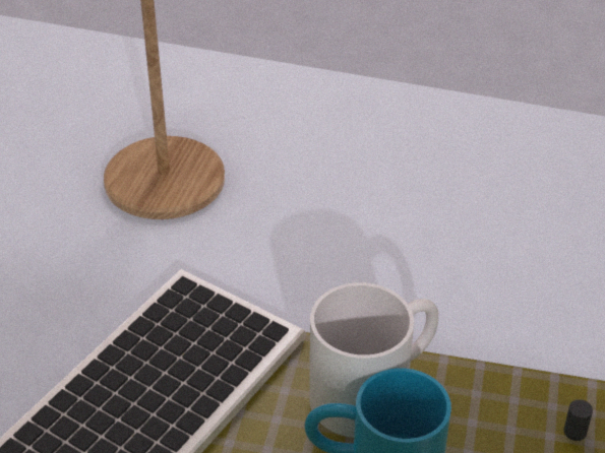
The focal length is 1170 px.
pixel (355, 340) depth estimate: 36.9 inches
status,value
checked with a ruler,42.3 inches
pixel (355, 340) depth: 42.3 inches
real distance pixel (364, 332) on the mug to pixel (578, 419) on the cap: 7.9 inches
